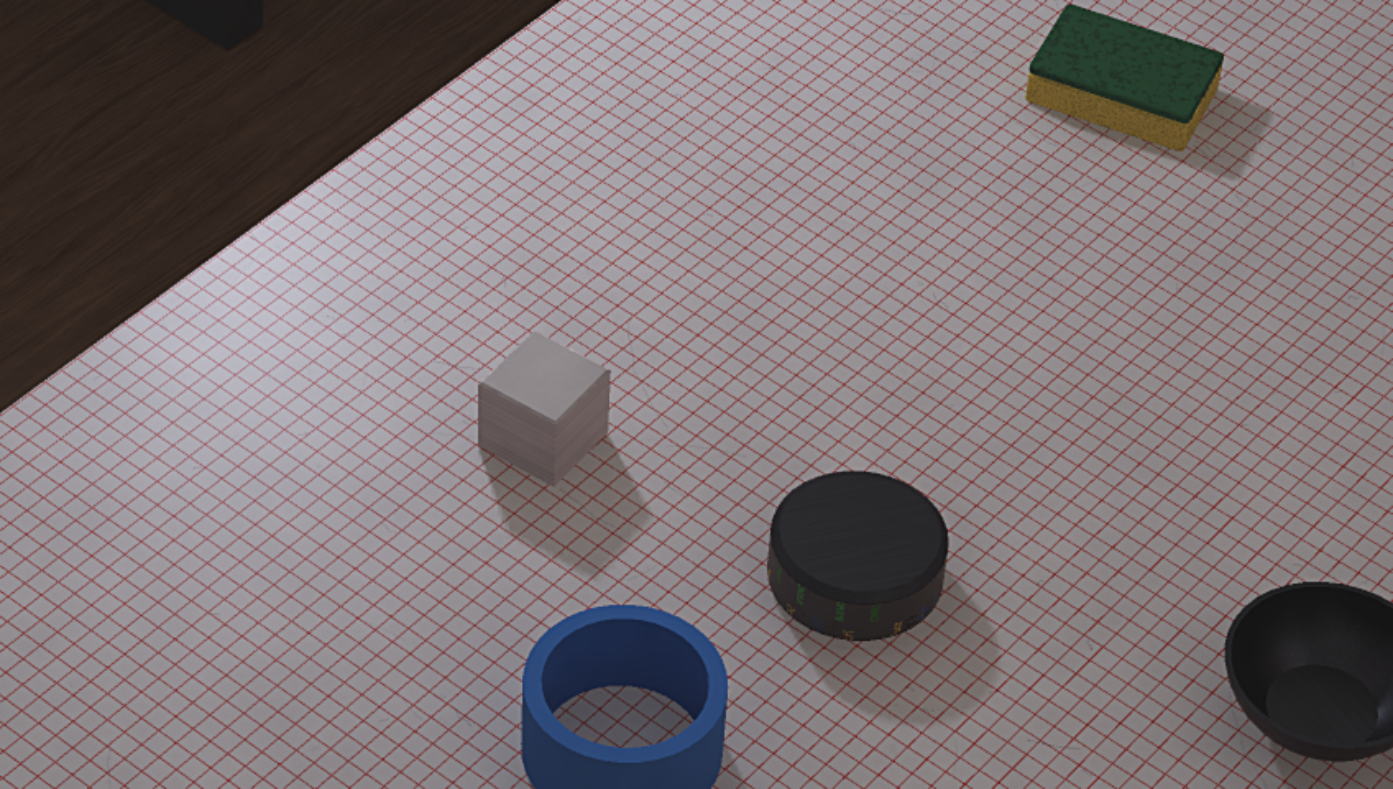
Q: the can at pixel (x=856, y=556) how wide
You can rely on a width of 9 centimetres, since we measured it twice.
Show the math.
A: True span ≈ 9.0 cm, as given
Answer: 9.0 cm
